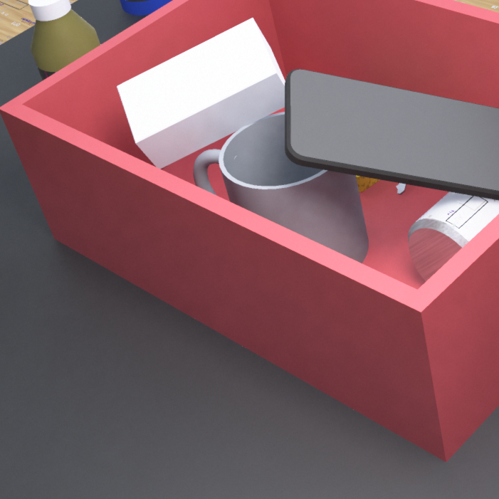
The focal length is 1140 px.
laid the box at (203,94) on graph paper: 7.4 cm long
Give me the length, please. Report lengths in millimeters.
74
